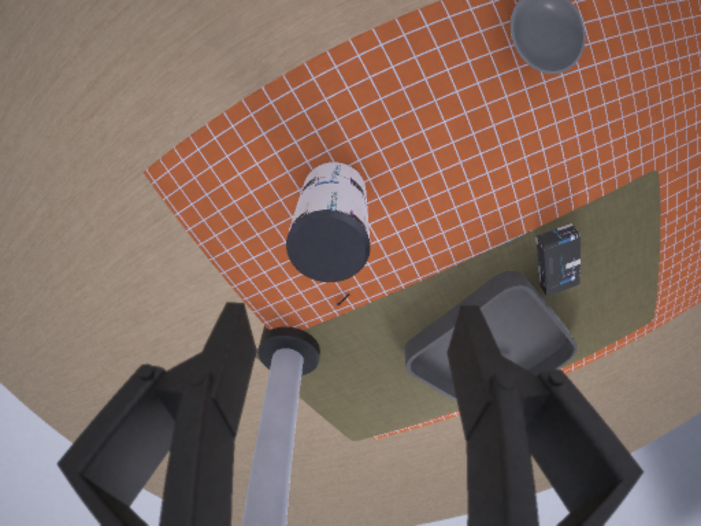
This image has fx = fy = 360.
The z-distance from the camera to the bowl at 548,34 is 27 centimetres.
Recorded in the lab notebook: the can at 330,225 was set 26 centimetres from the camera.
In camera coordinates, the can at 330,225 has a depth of 26 centimetres.
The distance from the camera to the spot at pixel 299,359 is 48 centimetres.
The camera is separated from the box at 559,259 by 39 centimetres.
